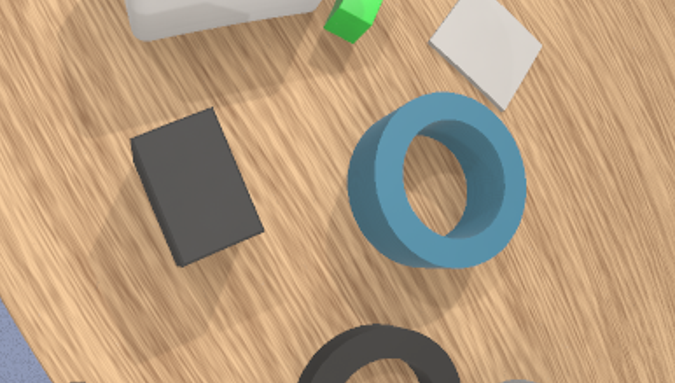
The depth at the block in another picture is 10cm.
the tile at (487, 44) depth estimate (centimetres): 42.6
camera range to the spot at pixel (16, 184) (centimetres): 30.7
